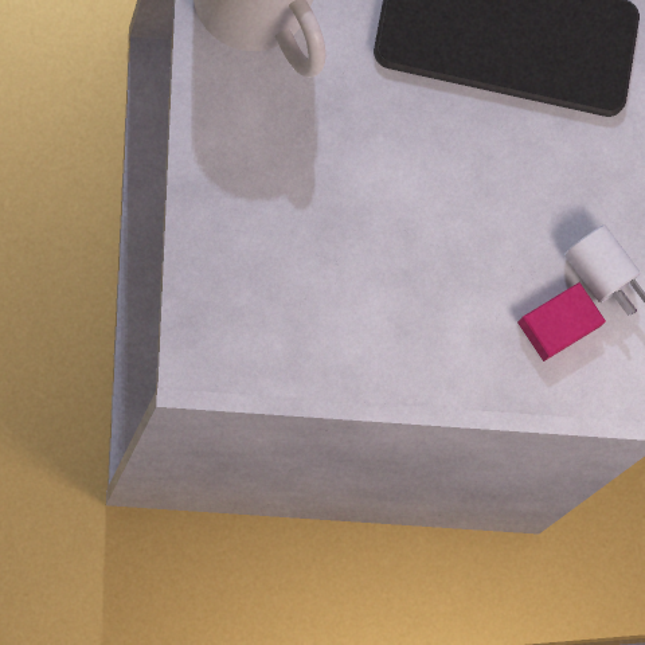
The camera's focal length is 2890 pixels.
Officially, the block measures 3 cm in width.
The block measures 3 cm across.
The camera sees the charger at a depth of 185 cm.
